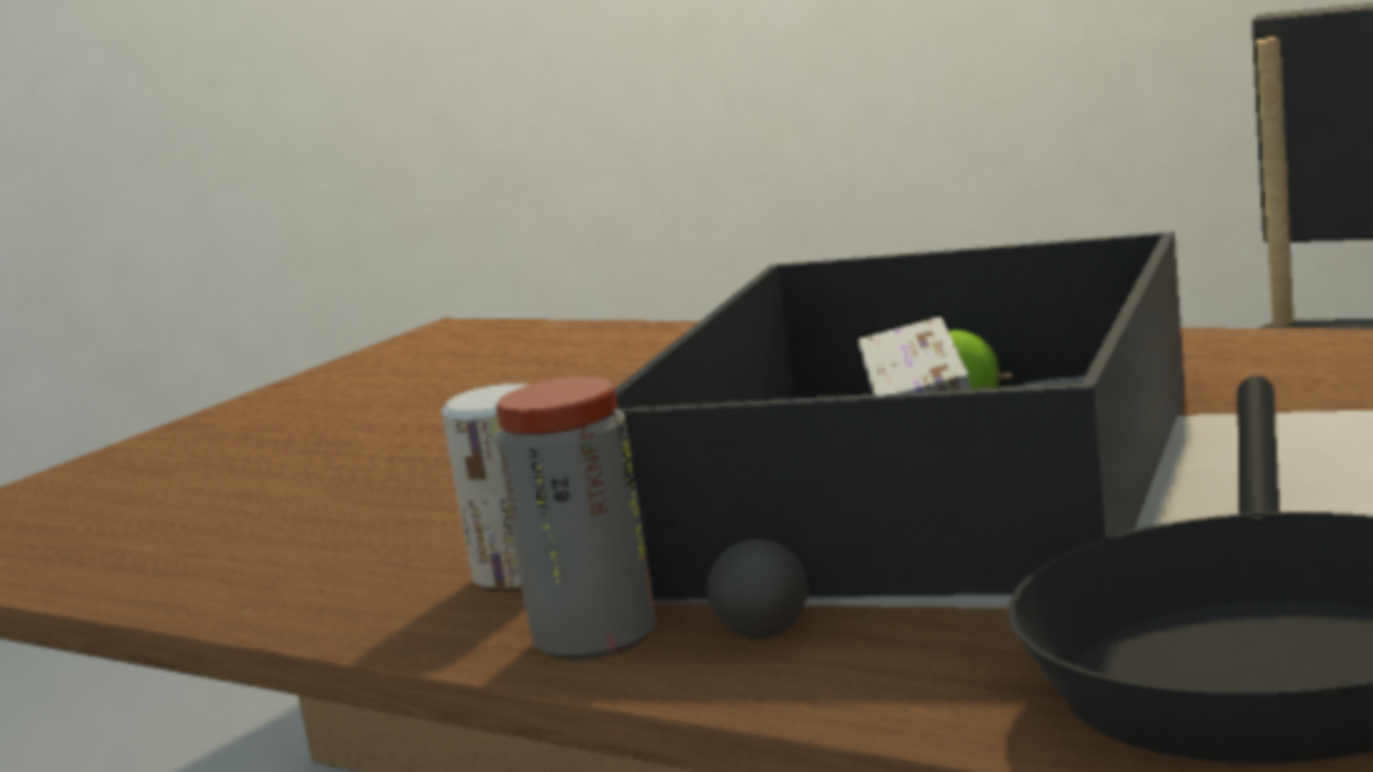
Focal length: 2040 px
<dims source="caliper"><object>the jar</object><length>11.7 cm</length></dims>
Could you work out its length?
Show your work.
Real span: about 11.7 cm (as stated)
No estimate is needed, so the answer is 11.7 cm.
